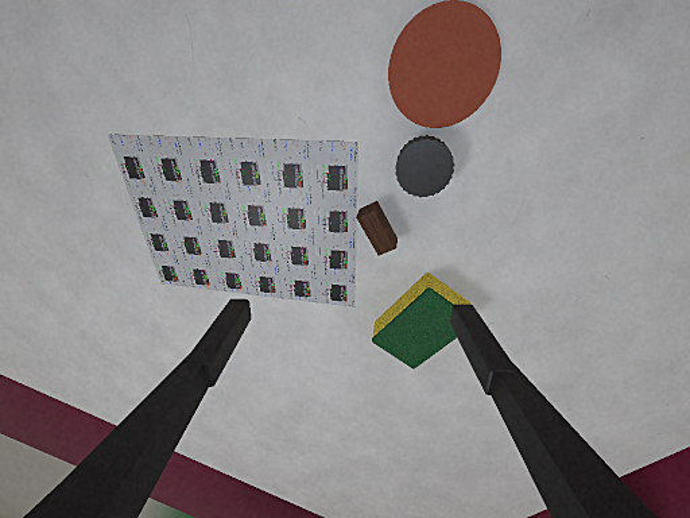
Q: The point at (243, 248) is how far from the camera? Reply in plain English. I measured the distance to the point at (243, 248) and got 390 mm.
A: The z-distance from the camera to the point at (243, 248) is 390 mm.
